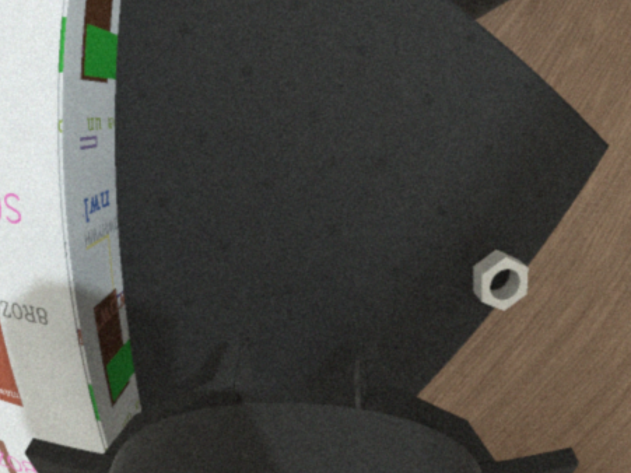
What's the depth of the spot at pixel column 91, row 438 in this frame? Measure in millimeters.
122mm
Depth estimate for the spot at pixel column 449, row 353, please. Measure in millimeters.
146mm
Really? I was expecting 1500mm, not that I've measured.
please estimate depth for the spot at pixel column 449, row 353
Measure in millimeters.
146mm
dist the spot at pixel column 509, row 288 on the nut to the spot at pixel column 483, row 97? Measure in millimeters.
63mm
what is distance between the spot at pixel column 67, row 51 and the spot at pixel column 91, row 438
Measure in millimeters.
119mm
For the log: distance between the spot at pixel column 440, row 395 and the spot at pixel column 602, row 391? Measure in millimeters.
558mm
